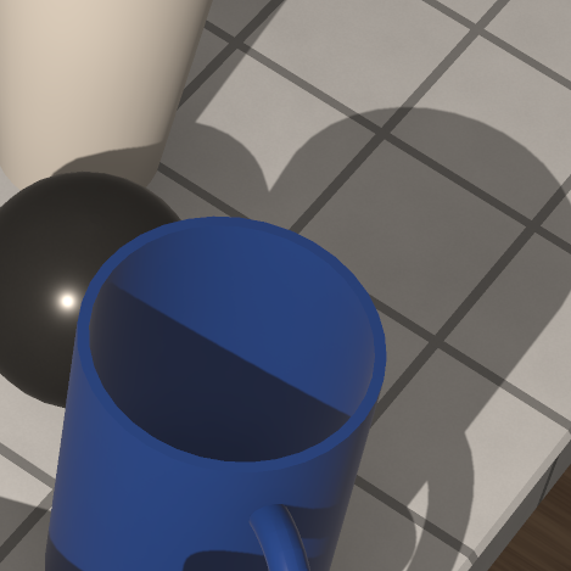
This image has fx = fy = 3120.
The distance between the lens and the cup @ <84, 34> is 85.7 cm.
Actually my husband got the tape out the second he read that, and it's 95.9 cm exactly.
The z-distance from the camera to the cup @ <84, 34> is 95.9 cm.
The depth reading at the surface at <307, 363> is 92.8 cm.
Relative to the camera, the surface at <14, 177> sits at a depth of 104.5 cm.
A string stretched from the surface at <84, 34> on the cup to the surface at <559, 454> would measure 20.9 cm.
